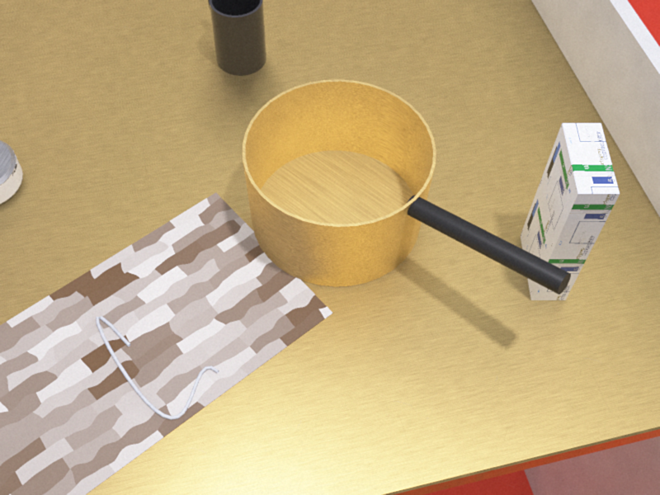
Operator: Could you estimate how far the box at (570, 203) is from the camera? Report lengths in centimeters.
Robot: ~73.7 cm
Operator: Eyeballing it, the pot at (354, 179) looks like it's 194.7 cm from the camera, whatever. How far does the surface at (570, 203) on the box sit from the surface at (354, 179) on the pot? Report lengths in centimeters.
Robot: ~29.1 cm
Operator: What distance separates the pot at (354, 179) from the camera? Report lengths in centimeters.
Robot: ~95.2 cm
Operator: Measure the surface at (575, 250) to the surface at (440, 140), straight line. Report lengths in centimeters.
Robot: ~26.8 cm
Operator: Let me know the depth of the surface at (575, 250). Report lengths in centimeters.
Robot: ~79 cm
